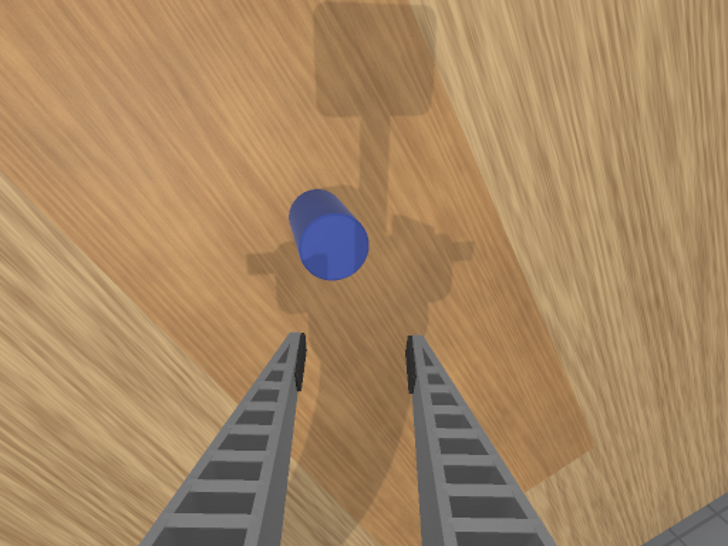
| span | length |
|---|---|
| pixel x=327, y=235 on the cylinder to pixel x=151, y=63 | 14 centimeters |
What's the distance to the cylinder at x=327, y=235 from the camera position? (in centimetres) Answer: 22.1 centimeters
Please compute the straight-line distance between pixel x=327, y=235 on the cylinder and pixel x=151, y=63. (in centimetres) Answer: 14 centimeters
